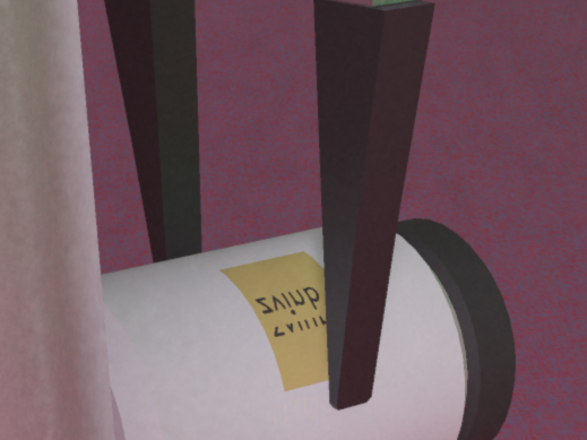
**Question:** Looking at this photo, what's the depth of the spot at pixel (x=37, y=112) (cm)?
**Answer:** 12.5 centimeters.

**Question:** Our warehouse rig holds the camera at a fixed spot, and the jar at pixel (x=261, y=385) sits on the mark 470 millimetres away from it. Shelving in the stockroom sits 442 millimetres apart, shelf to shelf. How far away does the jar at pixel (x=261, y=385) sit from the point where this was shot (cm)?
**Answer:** 47 centimeters.

